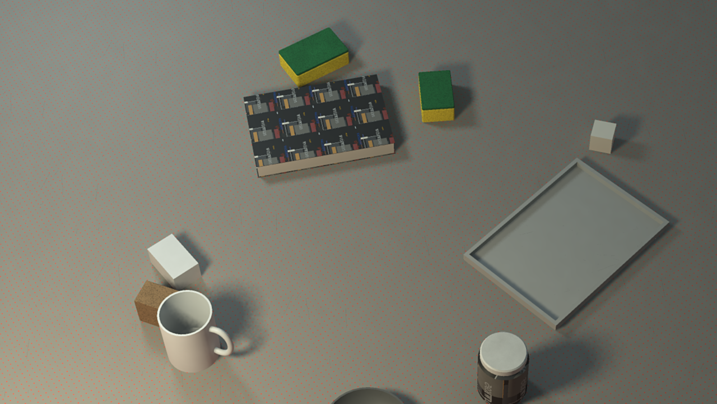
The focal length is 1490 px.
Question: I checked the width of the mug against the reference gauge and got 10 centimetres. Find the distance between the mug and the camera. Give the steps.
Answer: Real size = 10.0 cm (as stated)
Opposite edges: (164, 345), (213, 317)
Size in pixels = √((213 − 164)² + (345 − 317)²) = 56 px
Depth = focal length × real size ÷ size in pixels = 1490 × 10.0 ÷ 56 = 266.1 cm
